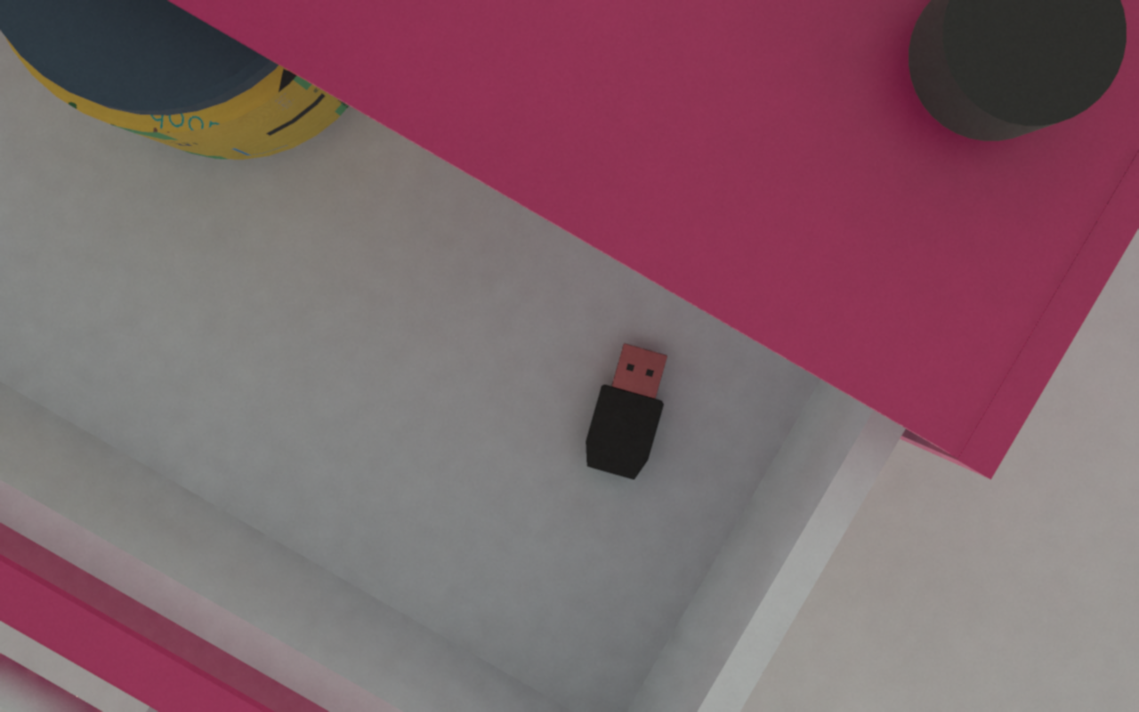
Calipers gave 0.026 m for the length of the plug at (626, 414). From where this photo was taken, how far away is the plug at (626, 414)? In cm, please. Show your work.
Actual size: about 2.6 cm (from the question)
Endpoints: (610, 473), (645, 349)
Apparent size = sqrt((645 - 610)^2 + (473 - 349)^2) = 129 px
Focal length: about 2040 px
Depth = focal length * actual size / apparent size = 2040 * 2.6 / 129 = 41.1 cm
